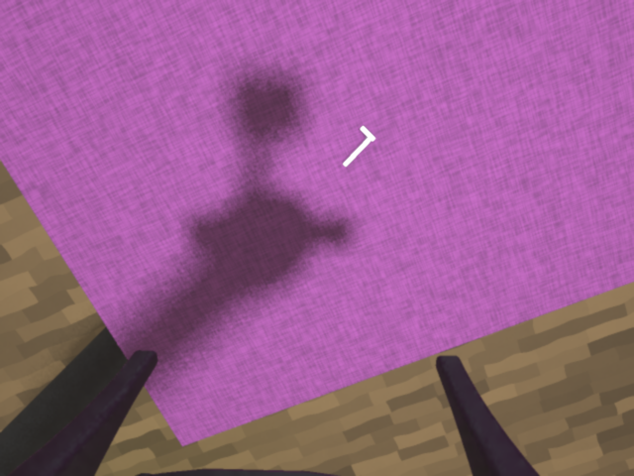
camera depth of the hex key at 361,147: 37 cm
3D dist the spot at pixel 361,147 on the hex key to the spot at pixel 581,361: 116.8 cm
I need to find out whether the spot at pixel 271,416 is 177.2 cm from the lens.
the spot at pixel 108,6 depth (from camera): 34.3 cm
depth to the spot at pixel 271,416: 123.9 cm
